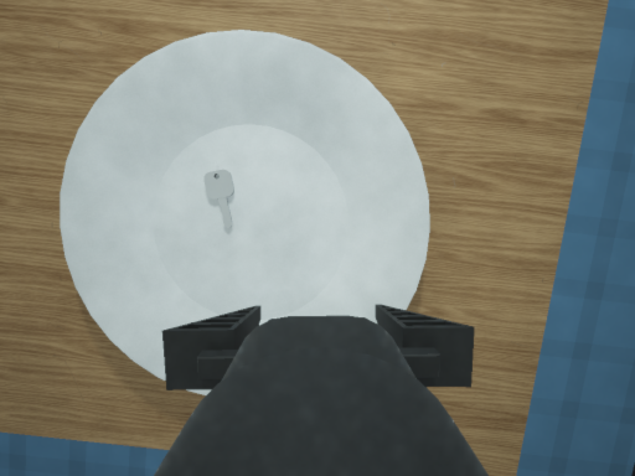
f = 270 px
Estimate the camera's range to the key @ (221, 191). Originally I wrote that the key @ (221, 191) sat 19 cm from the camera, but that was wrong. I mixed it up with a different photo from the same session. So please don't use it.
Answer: 20.5 cm
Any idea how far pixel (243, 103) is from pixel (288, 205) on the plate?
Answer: 8 cm
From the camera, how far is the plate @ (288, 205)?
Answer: 20.9 cm
